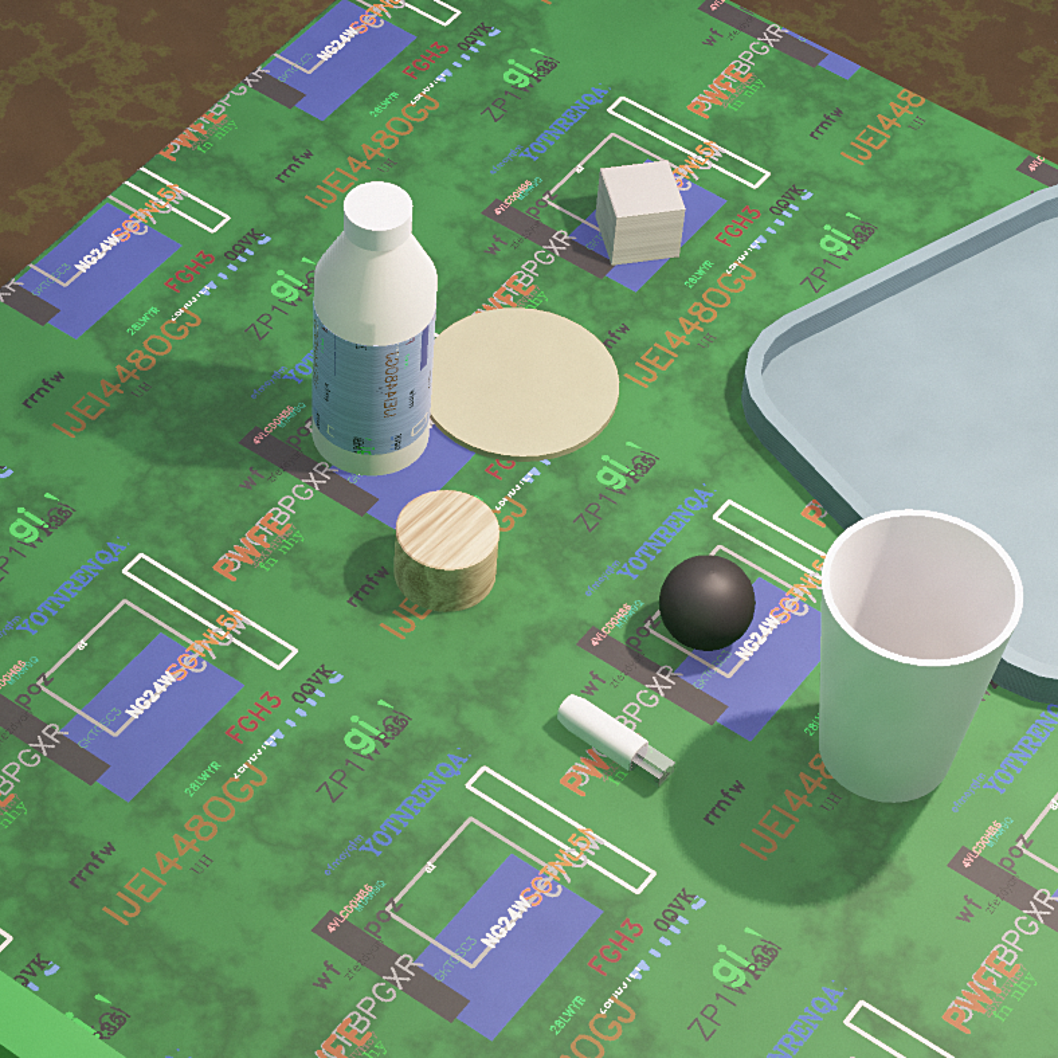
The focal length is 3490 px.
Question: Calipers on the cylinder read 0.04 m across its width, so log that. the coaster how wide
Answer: 0.08 m.

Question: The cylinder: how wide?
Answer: 0.04 m.

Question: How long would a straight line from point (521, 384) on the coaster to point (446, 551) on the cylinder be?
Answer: 0.12 m.

